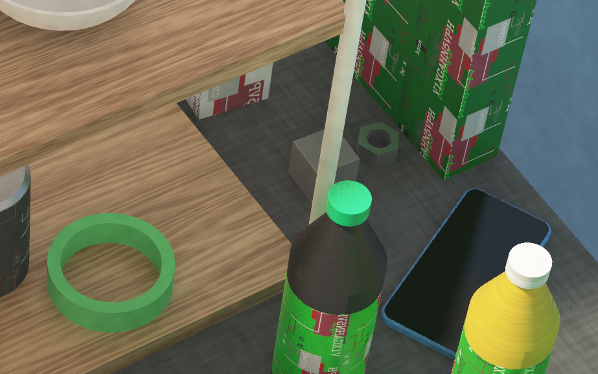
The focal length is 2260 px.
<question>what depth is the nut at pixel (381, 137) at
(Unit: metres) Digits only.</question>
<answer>1.86</answer>
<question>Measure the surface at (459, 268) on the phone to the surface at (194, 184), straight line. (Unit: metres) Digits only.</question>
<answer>0.22</answer>
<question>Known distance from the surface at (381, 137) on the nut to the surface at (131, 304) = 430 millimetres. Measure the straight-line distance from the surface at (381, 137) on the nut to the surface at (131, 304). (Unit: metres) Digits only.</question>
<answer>0.43</answer>
